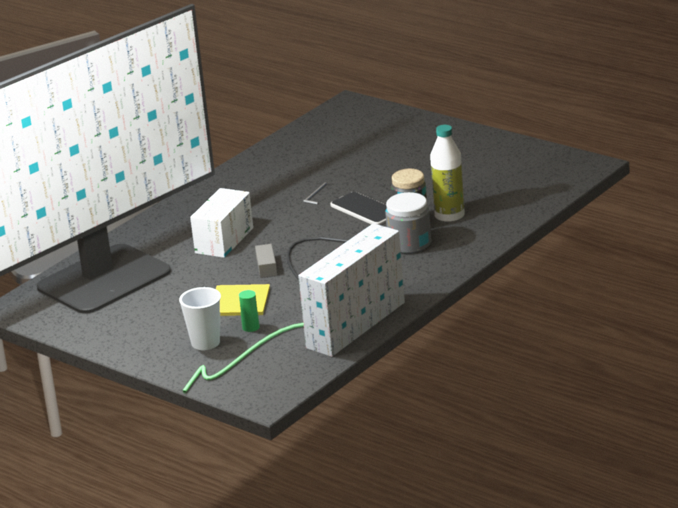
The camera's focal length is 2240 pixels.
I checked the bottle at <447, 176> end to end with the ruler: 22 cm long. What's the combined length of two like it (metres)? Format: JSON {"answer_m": 0.44}
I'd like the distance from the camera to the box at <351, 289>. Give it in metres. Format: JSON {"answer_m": 4.47}
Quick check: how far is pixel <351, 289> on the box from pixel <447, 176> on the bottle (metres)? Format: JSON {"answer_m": 0.52}
